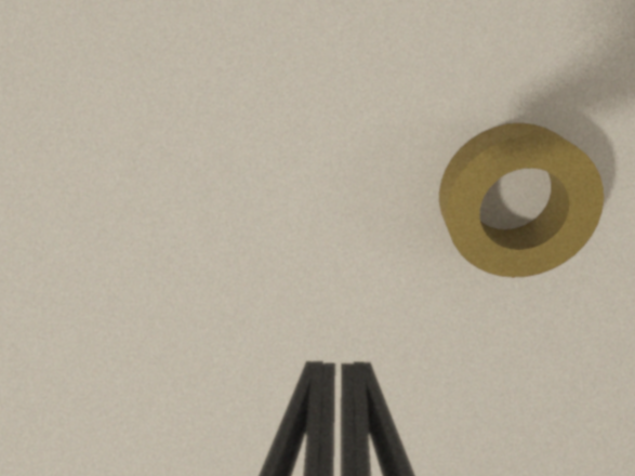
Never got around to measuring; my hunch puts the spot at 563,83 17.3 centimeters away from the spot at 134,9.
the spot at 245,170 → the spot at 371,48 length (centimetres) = 6.8
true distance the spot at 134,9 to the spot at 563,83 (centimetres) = 15.6
